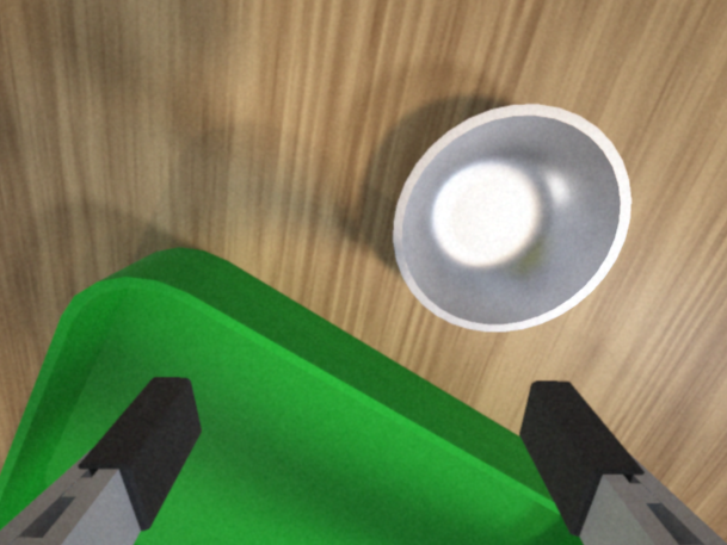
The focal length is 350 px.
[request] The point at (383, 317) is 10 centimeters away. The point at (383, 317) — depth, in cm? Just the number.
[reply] 10
